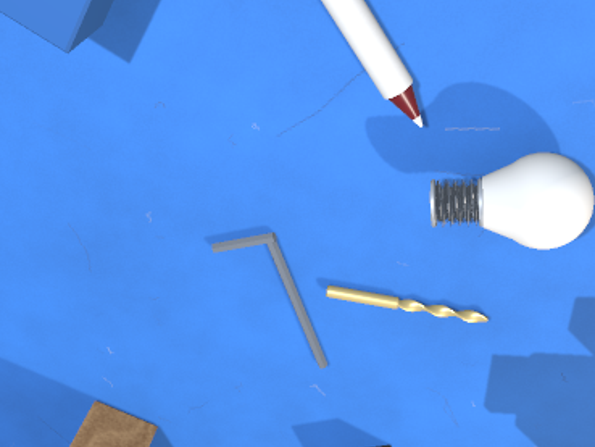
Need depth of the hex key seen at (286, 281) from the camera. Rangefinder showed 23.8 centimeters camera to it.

23.8 centimeters

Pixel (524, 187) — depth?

18.5 centimeters

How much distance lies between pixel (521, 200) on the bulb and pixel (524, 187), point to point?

0.3 centimeters

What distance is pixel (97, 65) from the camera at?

21.2 centimeters

